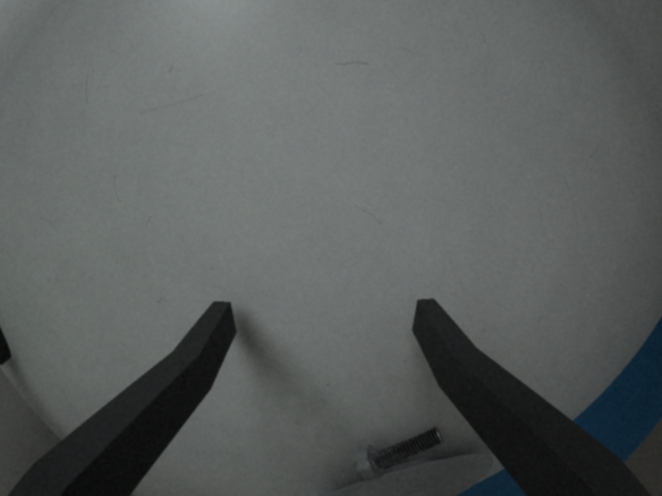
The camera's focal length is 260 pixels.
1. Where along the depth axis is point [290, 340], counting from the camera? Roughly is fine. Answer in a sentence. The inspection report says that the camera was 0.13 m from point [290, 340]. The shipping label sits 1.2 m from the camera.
The distance from the camera to point [290, 340] is 0.13 m.
